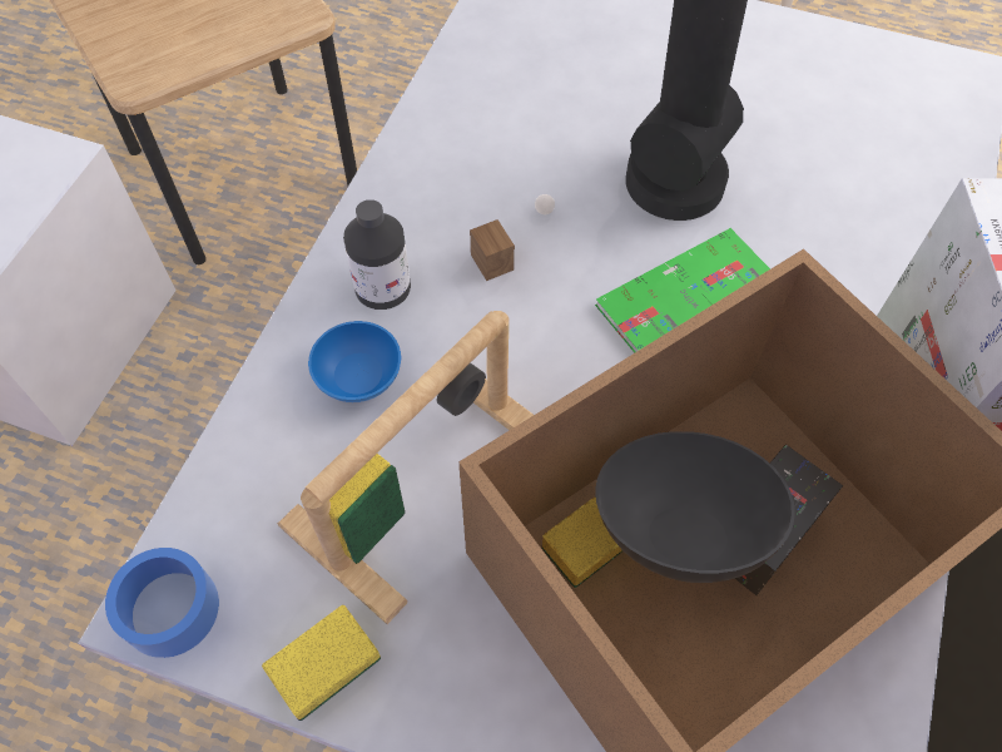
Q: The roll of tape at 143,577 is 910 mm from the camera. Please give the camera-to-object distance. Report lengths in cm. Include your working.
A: Depth = 91.0 cm (from the question)
Answer: 91.0 cm
